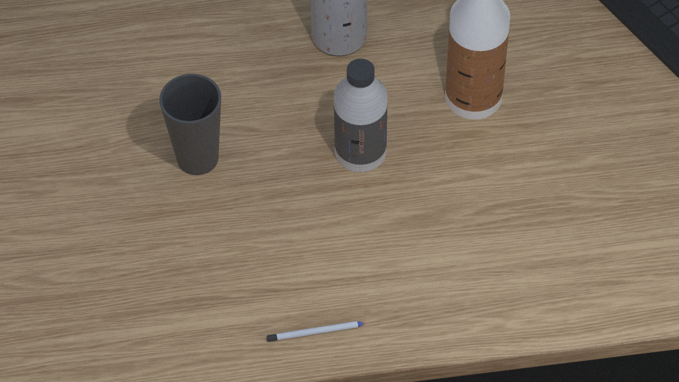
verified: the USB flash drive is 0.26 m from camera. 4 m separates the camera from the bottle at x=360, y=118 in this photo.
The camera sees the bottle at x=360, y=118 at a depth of 4 m.
